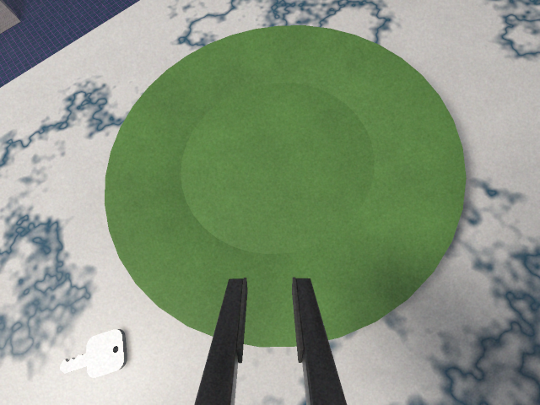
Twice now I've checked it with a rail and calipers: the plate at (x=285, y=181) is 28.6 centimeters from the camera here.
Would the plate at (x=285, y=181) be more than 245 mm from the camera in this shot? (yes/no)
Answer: yes
